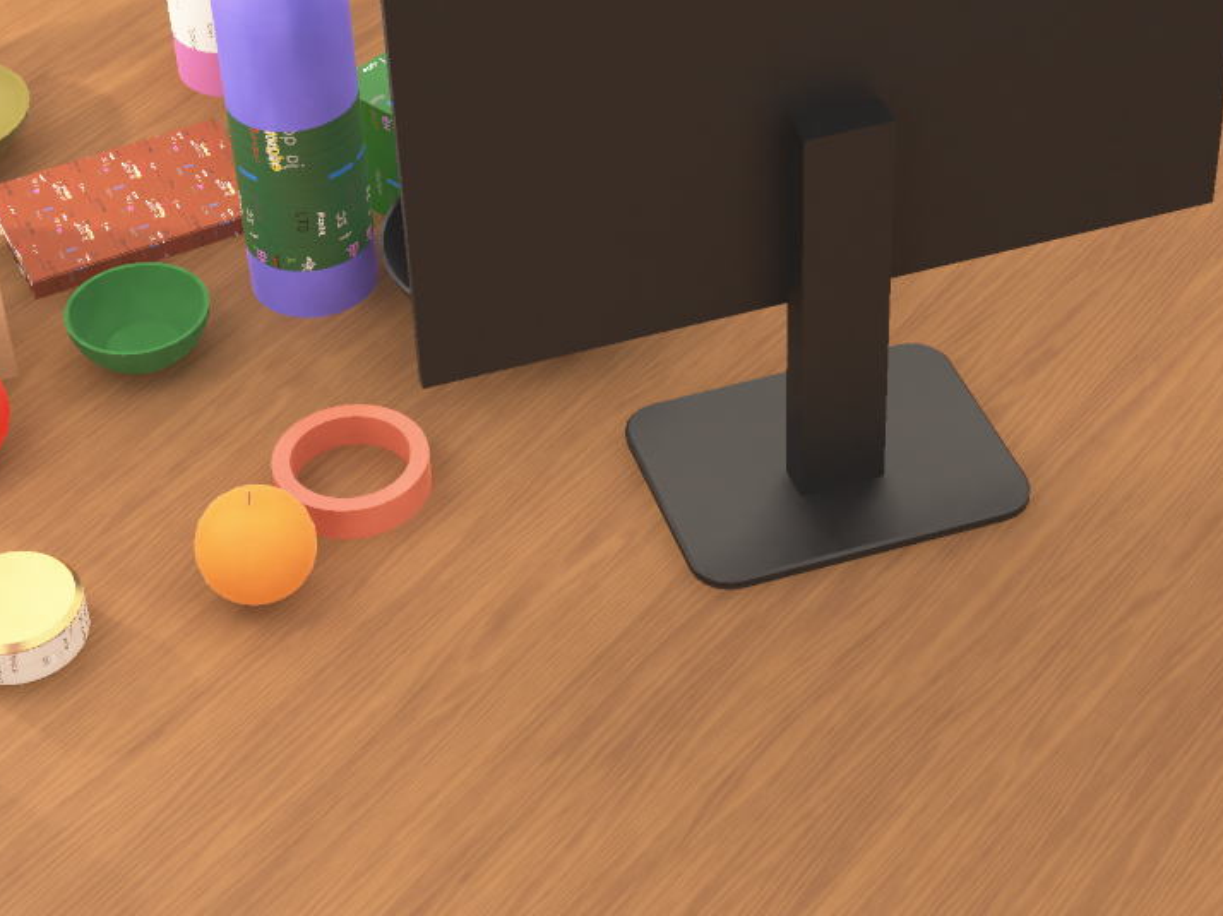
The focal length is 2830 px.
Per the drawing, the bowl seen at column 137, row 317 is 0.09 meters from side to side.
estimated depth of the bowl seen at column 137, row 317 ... 1.83 meters.
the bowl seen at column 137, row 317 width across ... 0.09 meters.
